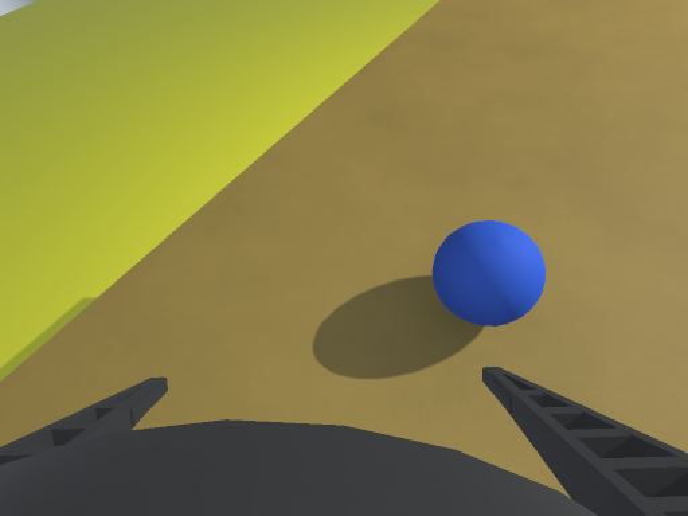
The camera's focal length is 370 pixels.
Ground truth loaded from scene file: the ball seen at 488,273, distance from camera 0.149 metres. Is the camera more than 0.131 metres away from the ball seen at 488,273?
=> yes
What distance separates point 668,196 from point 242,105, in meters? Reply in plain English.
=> The vector from point 668,196 to point 242,105 has a length of 2.566 metres.
